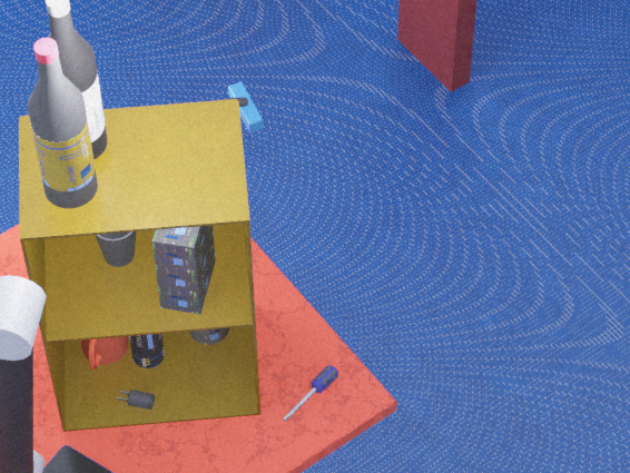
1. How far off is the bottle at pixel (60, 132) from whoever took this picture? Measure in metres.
2.59 m from the camera.
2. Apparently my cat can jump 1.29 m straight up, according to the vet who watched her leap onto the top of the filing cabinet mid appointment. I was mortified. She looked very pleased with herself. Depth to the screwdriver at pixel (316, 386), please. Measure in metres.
Estimated at 3.15 m.
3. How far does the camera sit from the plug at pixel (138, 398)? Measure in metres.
Maybe 3.14 m.
